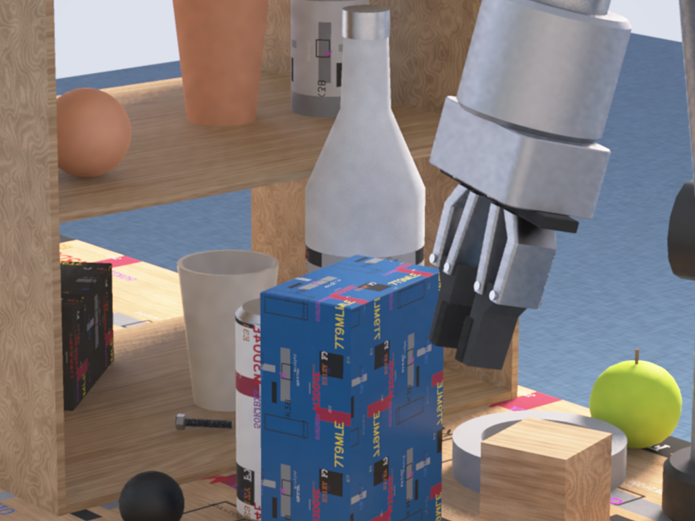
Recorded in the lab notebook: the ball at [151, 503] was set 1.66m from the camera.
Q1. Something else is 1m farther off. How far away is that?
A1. That comes to 2.66m.

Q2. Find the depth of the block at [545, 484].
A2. The depth is 1.66m.

